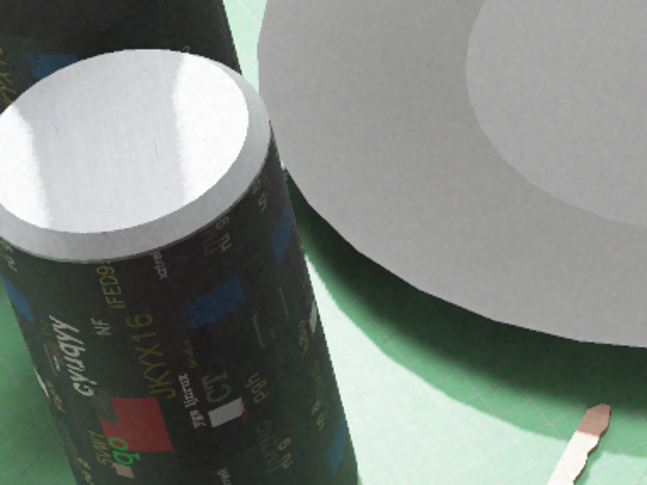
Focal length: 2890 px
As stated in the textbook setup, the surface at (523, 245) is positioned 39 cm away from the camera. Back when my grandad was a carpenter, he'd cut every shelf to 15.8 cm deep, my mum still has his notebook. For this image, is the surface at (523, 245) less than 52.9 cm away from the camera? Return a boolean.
True
